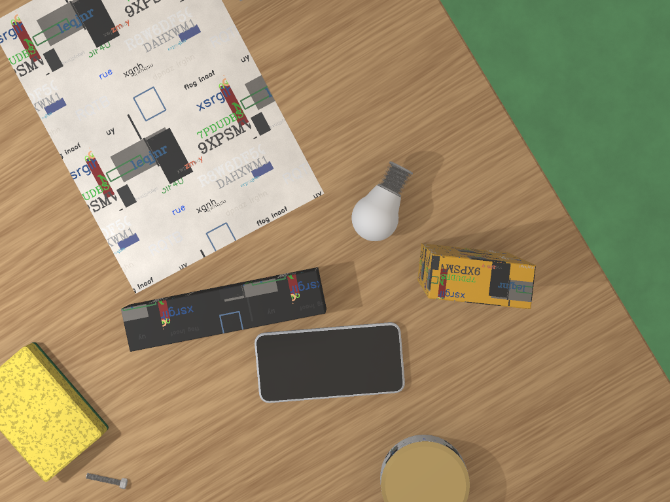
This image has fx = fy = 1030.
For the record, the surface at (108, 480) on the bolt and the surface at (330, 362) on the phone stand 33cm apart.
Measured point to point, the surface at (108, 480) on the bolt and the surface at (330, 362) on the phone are 33cm apart.
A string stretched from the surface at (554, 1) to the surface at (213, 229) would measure 112cm.
